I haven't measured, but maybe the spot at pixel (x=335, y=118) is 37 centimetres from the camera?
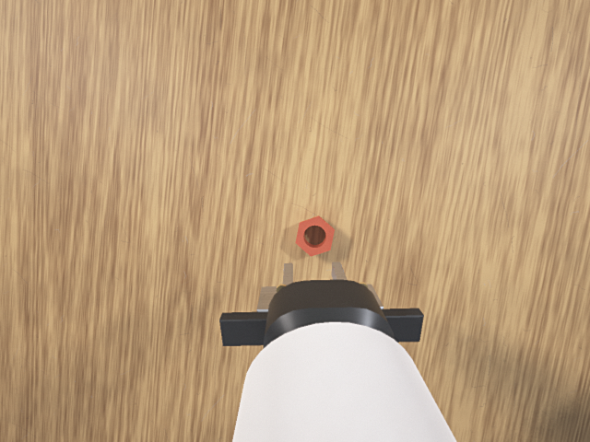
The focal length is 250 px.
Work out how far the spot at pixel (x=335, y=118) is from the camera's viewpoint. About 28 centimetres.
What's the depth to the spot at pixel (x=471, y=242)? It's 27.5 centimetres away.
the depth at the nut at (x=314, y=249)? The nut at (x=314, y=249) sits about 27.1 centimetres away.
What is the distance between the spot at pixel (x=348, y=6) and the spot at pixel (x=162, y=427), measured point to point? Straight line: 55.1 centimetres.
